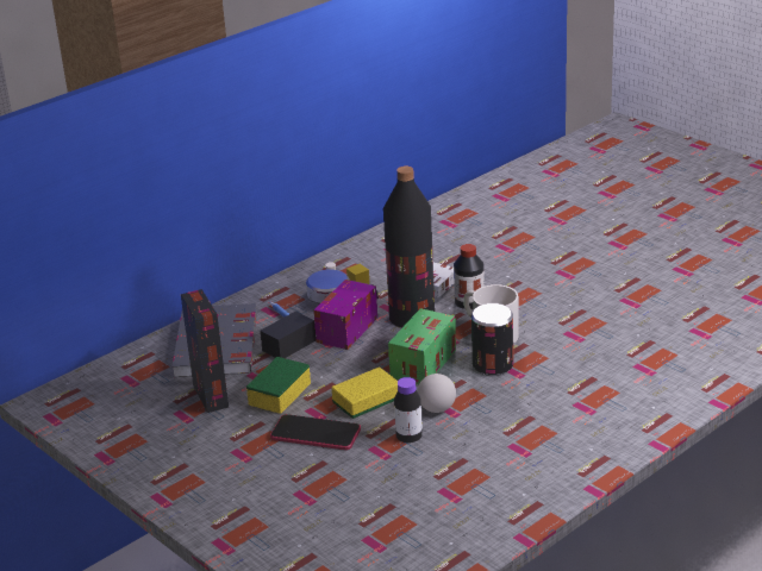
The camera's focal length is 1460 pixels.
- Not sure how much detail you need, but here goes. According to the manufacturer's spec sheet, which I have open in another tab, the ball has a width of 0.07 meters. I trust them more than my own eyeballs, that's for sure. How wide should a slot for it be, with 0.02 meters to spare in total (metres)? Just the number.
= 0.09
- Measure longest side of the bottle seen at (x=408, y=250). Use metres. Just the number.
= 0.33
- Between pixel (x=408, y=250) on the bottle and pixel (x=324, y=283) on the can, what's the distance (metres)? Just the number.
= 0.29
